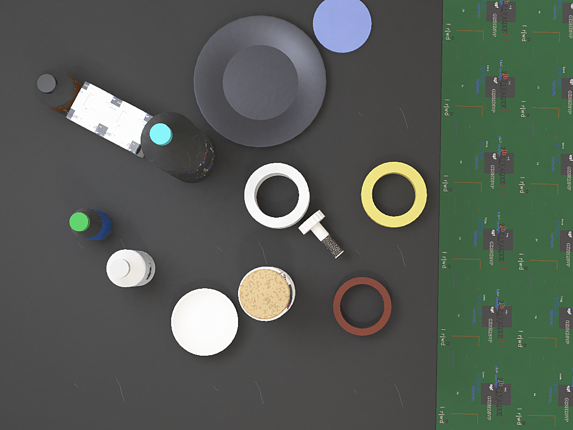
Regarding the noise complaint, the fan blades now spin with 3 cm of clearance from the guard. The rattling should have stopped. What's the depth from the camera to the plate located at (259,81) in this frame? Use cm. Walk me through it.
Real size ≈ 22.8 cm
Edges: (213, 35), (306, 127)
Size in the image = sqrt((306 - 213)^2 + (127 - 35)^2) = 131 px
Focal length ≈ 1000 px
Distance = focal length * real size / size in the image = 1000 * 22.8 / 131 = 174.0 cm
